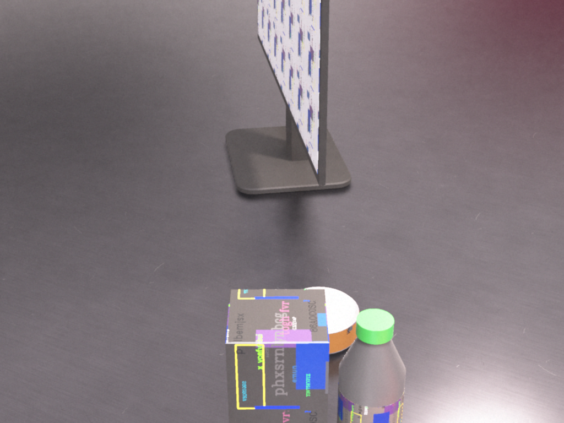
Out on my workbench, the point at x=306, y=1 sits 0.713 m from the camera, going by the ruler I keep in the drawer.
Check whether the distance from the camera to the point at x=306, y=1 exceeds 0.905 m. No
